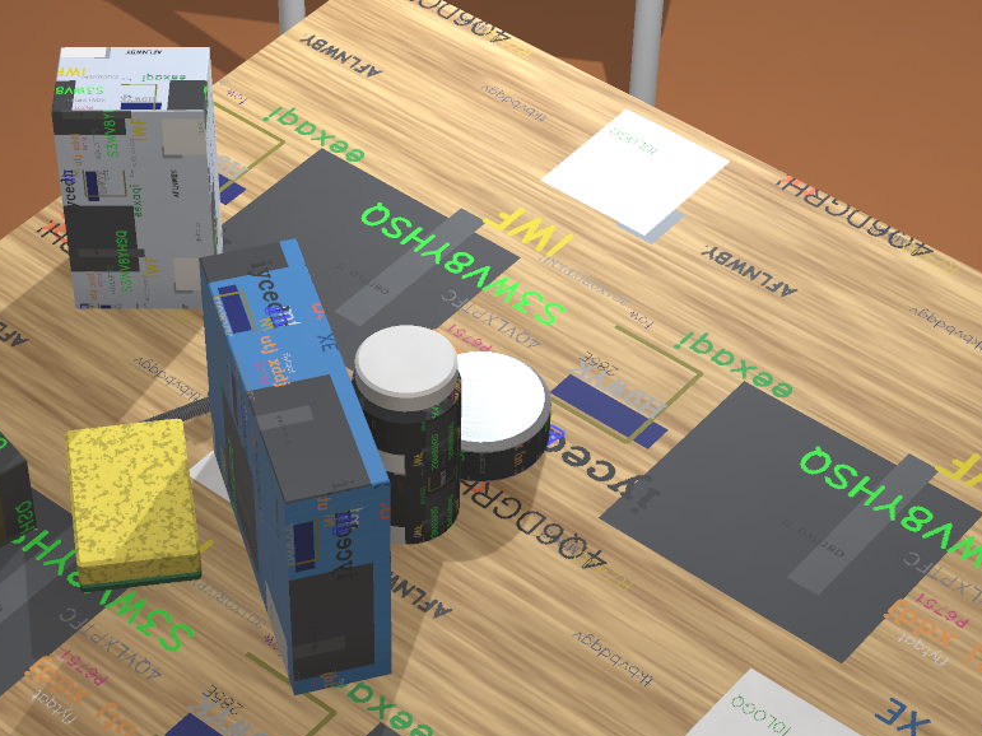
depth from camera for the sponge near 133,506 1.63 m
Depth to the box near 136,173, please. 1.7 m
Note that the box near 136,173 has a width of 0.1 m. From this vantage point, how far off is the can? 1.69 m
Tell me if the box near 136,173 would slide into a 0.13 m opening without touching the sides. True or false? True
